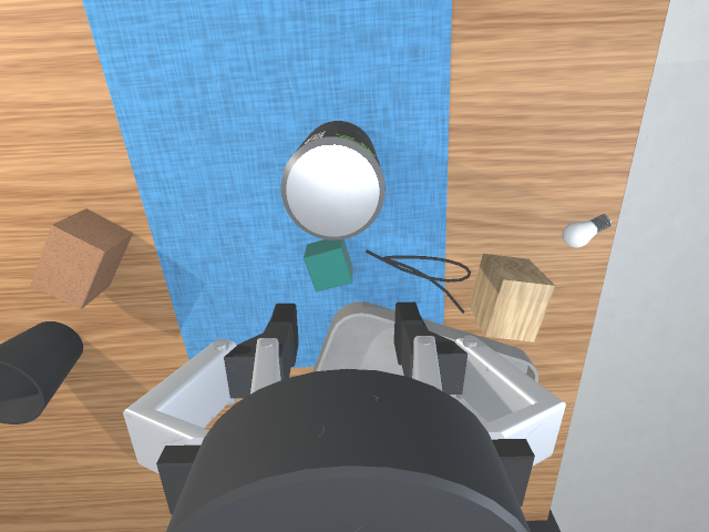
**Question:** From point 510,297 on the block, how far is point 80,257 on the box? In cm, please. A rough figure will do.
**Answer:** About 38cm

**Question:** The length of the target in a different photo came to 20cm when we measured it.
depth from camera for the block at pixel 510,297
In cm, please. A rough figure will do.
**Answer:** About 35cm

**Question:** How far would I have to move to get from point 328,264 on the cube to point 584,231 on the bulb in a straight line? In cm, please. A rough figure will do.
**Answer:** About 24cm

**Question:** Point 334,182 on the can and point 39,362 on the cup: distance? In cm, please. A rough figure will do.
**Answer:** About 34cm

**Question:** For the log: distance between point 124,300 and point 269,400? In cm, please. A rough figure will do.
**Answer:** About 41cm

